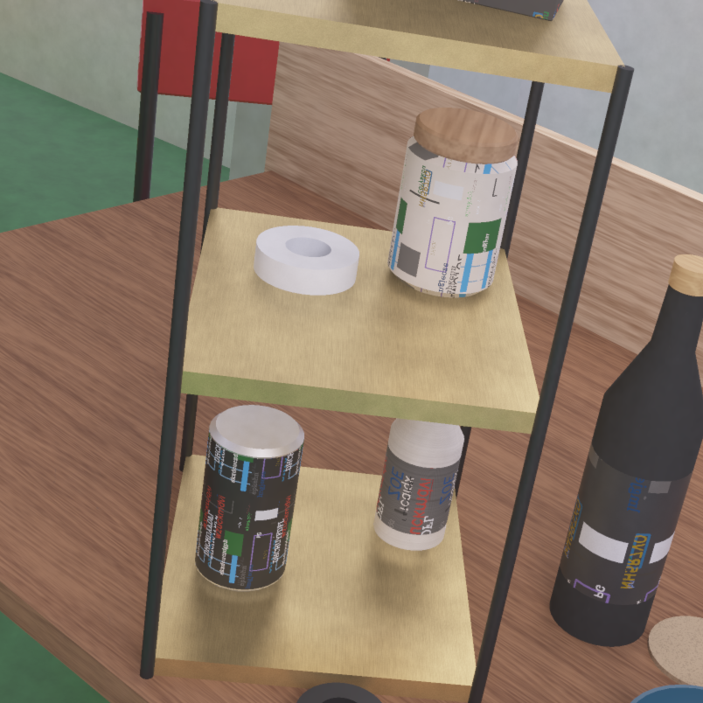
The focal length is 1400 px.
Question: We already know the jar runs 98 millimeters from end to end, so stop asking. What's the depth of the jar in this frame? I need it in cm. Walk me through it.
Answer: Physical size = 9.8 cm, as given
Endpoints: (438, 296), (469, 110)
Size in the image = sqrt((469 - 438)**2 + (296 - 110)**2) = 189 px
Distance from the camera = focal length * physical size / size in the image = 1400 * 9.8 / 189 = 72.6 cm
